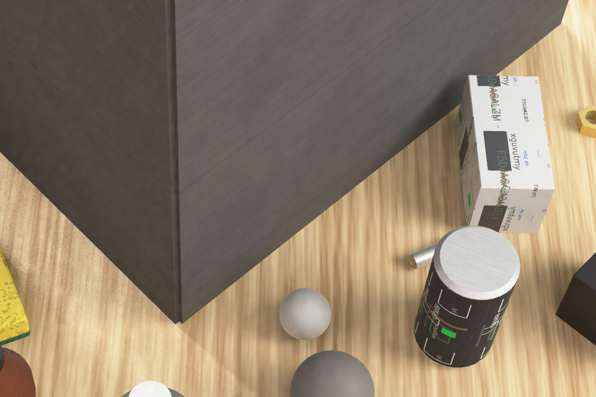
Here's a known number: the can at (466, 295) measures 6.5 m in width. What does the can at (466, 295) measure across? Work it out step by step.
6.5 m can't be right, so I'll go by the picture.
Distance: about 103.5 cm
Endpoints: (424, 285), (506, 308)
Size in pixels = sqrt((506 - 424)^2 + (308 - 285)^2) = 85 px
Focal length: about 1340 px
Actual size = distance * size in pixels / focal length = 103.5 * 85 / 1340 = 6.6 cm
